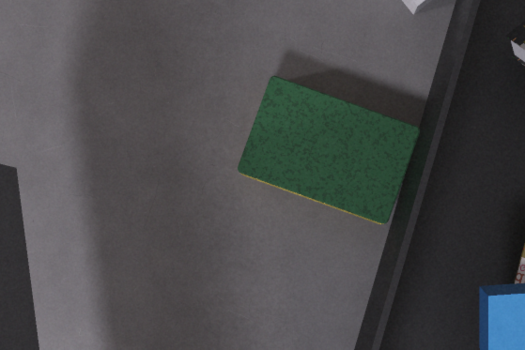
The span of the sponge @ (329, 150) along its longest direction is 11.1 centimetres.
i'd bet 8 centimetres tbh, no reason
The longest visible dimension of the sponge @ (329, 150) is 11.1 centimetres.
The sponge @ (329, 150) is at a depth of 90 centimetres.
